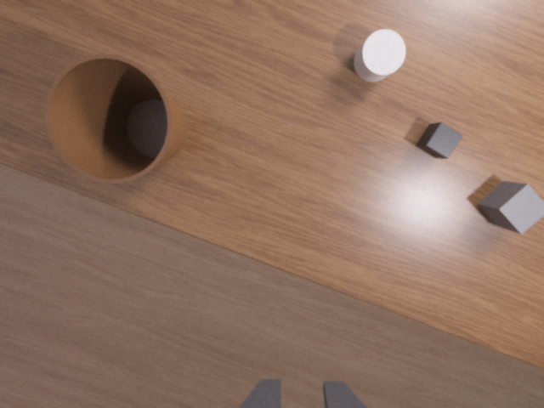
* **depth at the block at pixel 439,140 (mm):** 305
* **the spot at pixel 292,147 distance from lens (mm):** 329
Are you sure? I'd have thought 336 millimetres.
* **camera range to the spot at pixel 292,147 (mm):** 329
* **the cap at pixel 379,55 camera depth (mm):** 287
